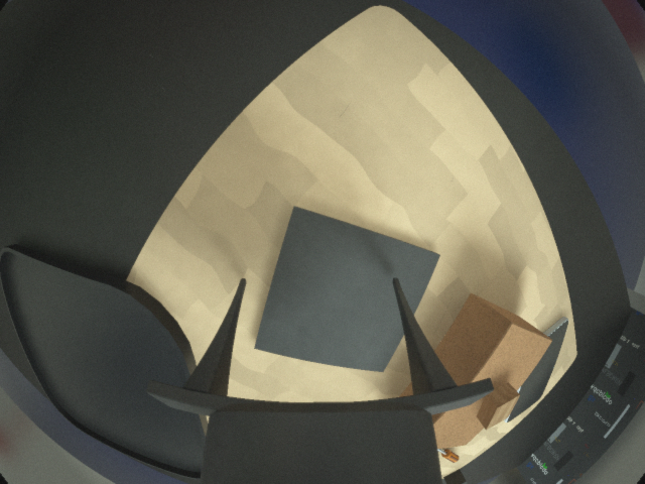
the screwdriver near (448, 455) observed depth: 19 centimeters
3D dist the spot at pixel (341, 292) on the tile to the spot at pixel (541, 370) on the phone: 27.9 centimeters
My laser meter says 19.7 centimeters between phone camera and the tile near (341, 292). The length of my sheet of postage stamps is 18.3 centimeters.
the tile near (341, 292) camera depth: 19.7 centimeters
